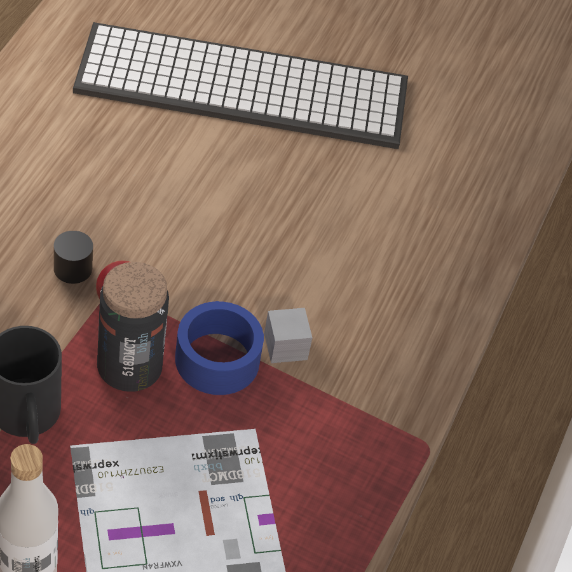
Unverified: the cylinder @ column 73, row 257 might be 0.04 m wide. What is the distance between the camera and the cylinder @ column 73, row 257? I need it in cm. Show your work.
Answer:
Physical size ≈ 4.6 cm
Edges: (53, 257), (92, 257)
Apparent size = 92 - 53 = 39 px
Focal length ≈ 1630 px
Distance = focal length · physical size / apparent size = 1630 · 4.6 / 39 = 192.3 cm
